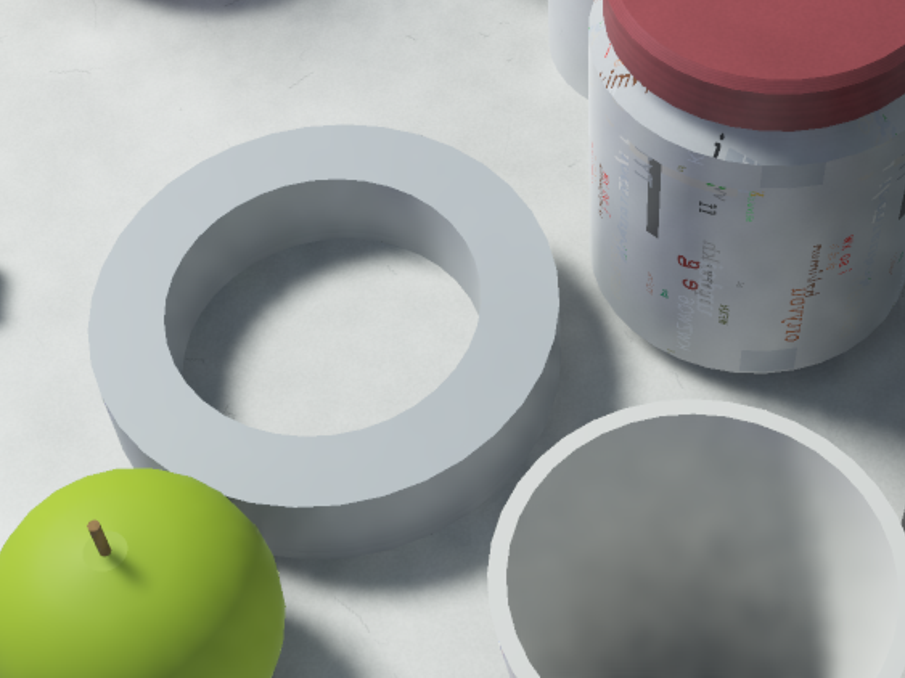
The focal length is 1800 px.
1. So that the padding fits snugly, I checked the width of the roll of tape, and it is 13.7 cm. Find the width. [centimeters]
13.7 cm.
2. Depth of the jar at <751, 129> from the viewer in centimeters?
About 45.2 cm.
